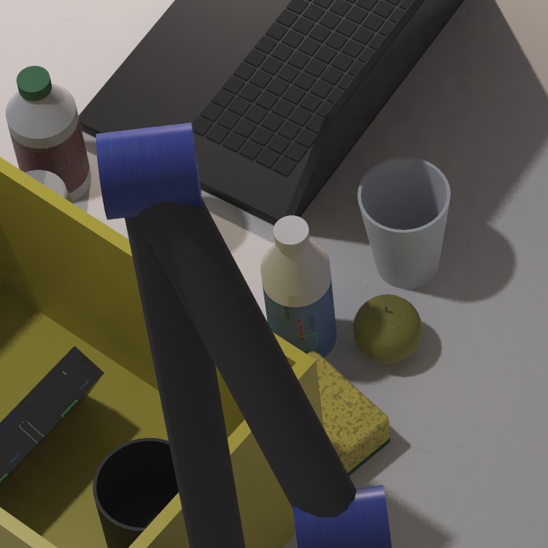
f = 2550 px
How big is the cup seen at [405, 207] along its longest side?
Approximately 0.4 ft.
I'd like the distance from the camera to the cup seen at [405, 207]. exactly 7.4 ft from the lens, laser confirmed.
7.4 ft.
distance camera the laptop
Approximately 7.8 ft.
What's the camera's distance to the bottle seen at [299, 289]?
Approximately 6.9 ft.
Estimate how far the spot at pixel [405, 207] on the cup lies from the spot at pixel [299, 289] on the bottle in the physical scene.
Approximately 0.6 ft.
